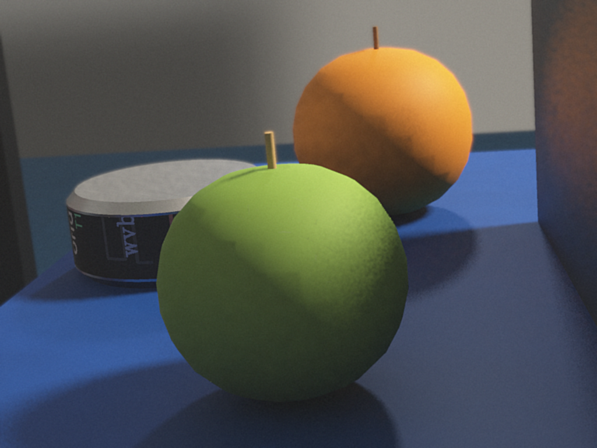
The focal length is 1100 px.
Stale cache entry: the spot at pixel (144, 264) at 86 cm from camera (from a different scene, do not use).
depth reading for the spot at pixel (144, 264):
42.5 cm
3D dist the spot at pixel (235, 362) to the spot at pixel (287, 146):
454.5 cm
